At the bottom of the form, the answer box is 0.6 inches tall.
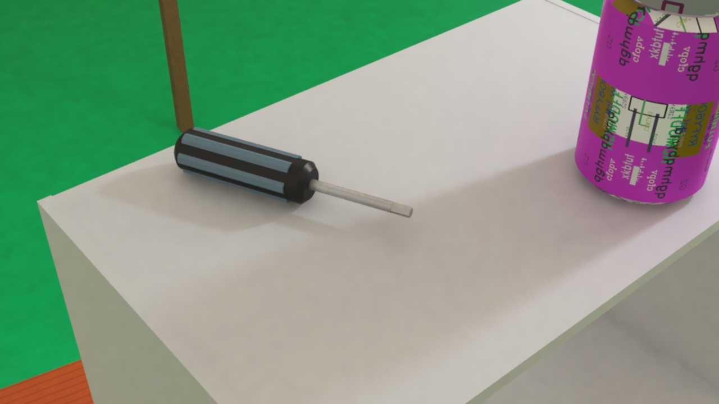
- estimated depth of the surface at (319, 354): 15.1 inches
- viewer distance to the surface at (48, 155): 111.3 inches
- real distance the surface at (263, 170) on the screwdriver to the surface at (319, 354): 4.4 inches
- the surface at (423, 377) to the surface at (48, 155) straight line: 104.9 inches
